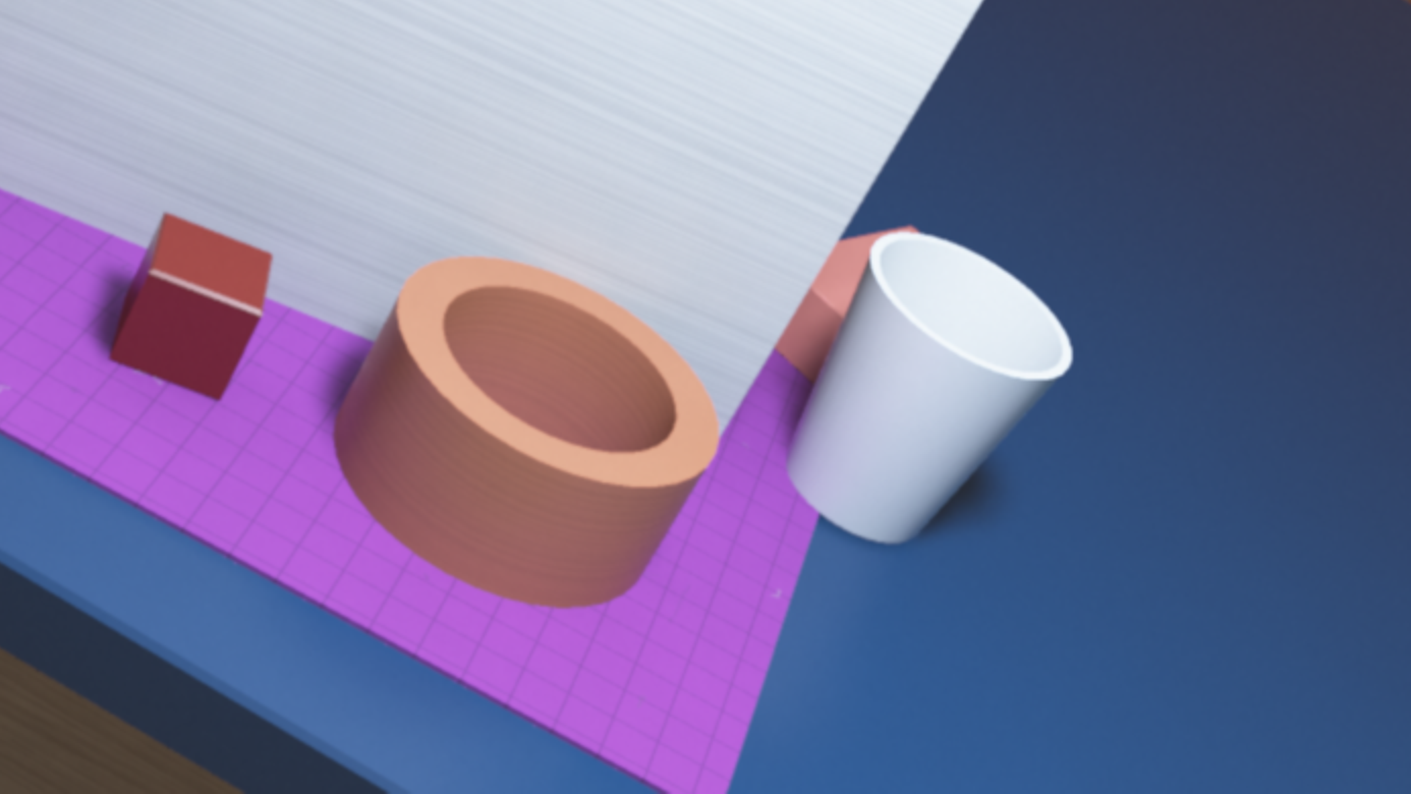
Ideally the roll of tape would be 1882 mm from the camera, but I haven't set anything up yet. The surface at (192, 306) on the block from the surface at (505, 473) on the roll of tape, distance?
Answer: The Euclidean distance from the surface at (192, 306) on the block to the surface at (505, 473) on the roll of tape measures 103 mm.
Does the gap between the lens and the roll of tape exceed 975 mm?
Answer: No
